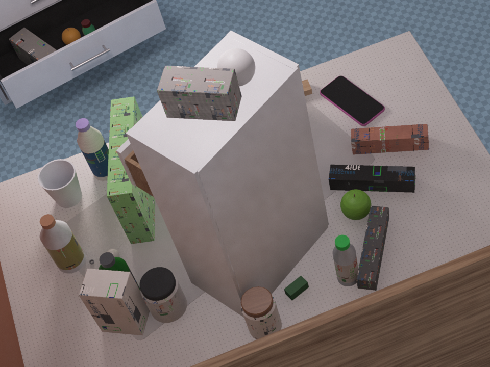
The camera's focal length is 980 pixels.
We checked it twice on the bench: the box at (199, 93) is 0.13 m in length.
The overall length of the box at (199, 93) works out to 0.13 m.
